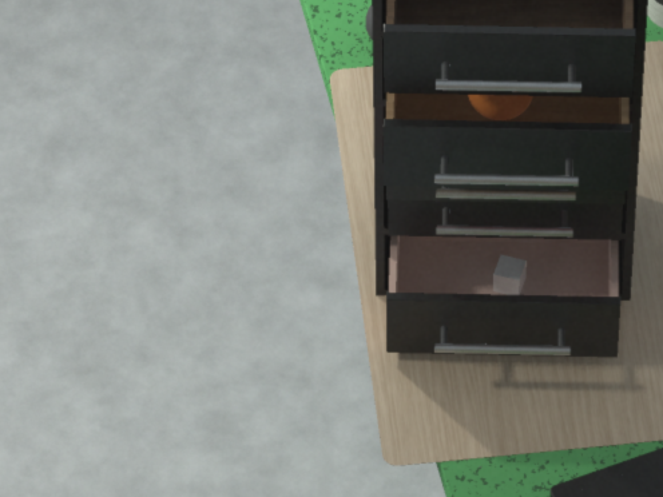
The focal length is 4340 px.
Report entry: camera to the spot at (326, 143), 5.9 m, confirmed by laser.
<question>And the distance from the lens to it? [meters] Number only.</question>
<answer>5.9</answer>
